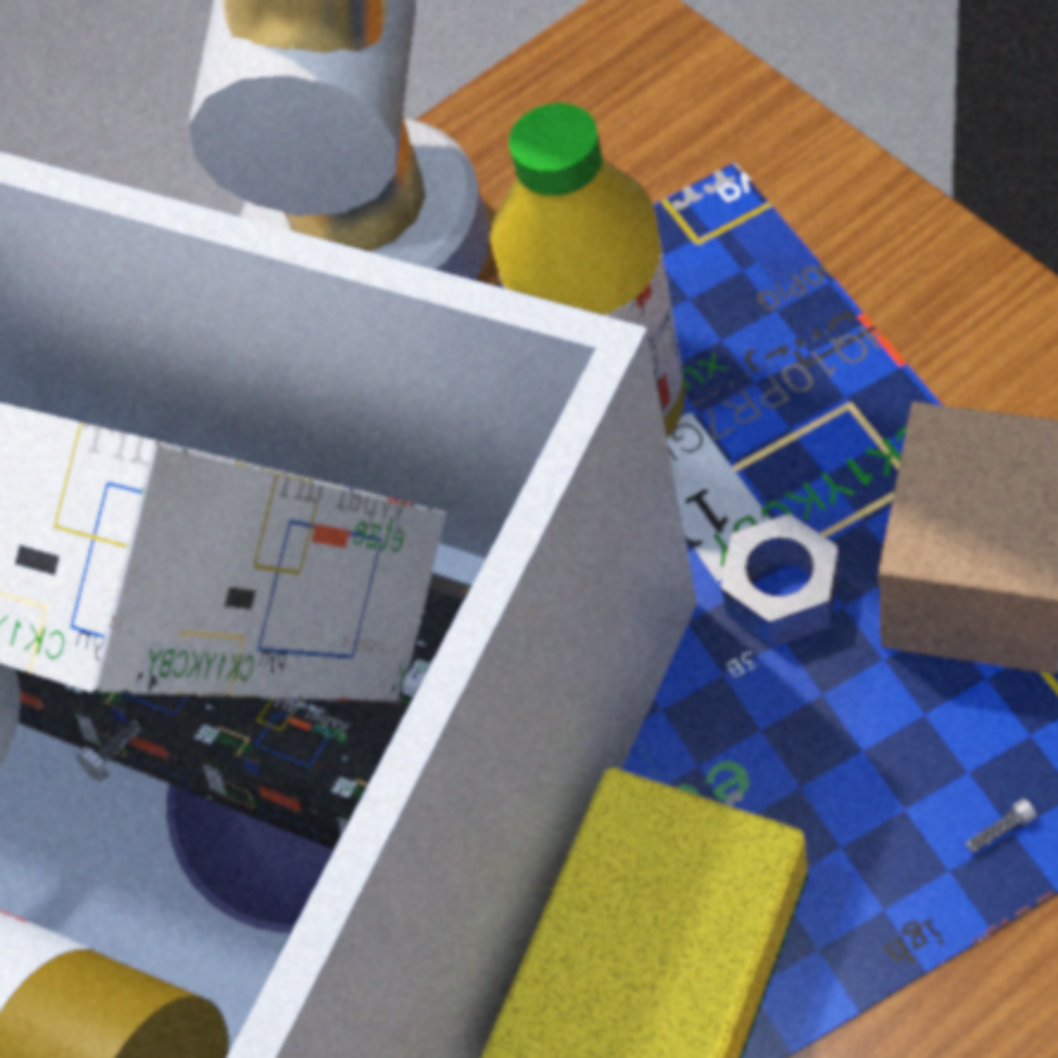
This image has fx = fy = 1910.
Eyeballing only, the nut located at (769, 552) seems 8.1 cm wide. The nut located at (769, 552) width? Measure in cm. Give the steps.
Distance from the camera ≈ 68.2 cm
Edges: (726, 571), (836, 589)
Apparent size = √((836 - 726)² + (589 - 571)²) = 111 px
Real size = distance from the camera × apparent size / focal length = 68.2 × 111 / 1910 = 4.0 cm
